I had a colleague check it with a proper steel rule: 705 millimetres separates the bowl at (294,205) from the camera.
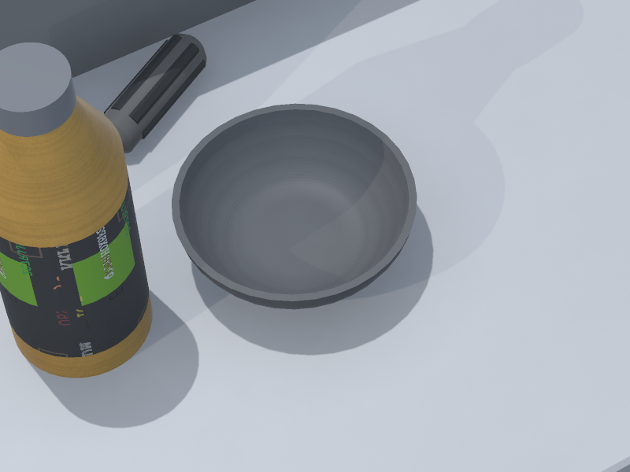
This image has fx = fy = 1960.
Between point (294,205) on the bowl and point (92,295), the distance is 101 millimetres.
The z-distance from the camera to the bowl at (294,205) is 705 millimetres.
